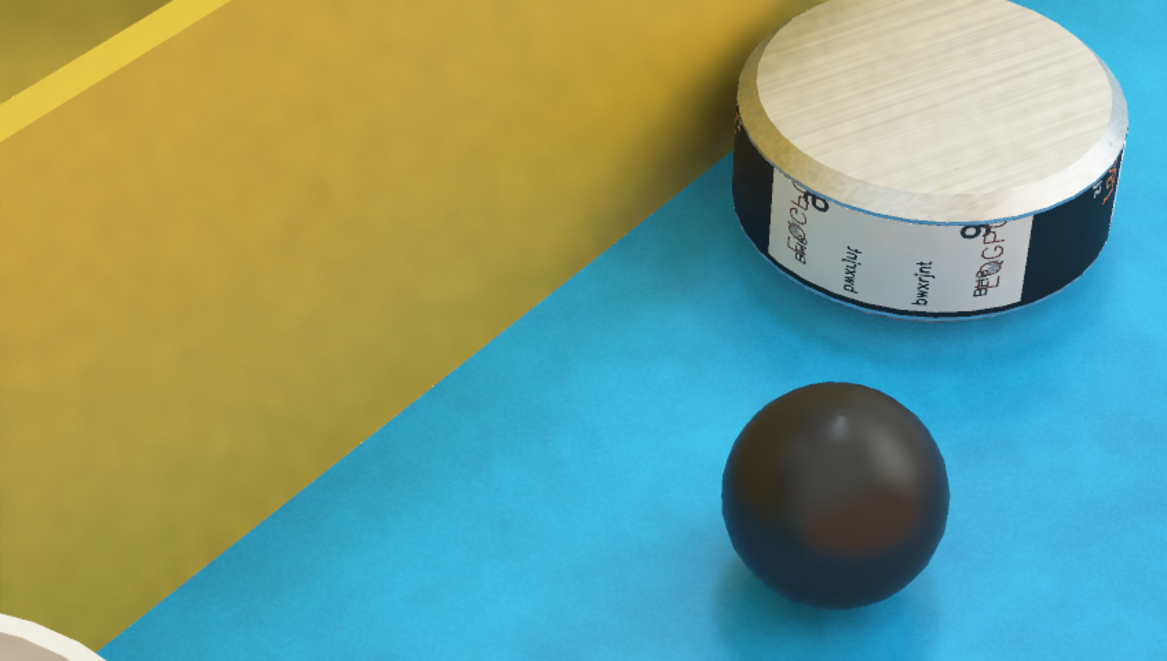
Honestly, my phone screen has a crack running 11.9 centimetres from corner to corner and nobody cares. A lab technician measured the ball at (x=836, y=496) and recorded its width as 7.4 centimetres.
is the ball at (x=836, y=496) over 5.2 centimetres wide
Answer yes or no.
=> Yes.
